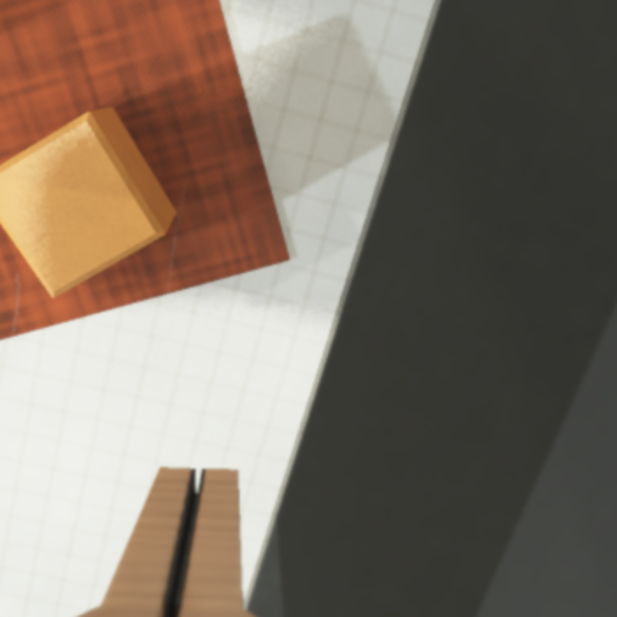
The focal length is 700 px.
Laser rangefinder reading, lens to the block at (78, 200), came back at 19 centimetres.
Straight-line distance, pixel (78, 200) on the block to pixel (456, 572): 36.7 centimetres.
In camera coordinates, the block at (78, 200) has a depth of 19 centimetres.
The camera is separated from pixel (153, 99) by 22 centimetres.
